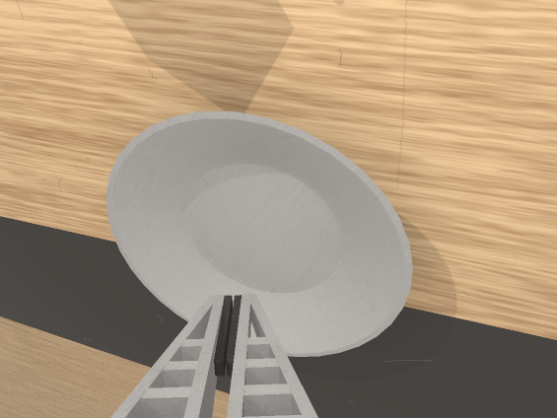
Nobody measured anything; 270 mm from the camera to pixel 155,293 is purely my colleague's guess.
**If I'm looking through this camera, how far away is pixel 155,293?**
242 mm

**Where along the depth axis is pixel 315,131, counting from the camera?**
178 mm

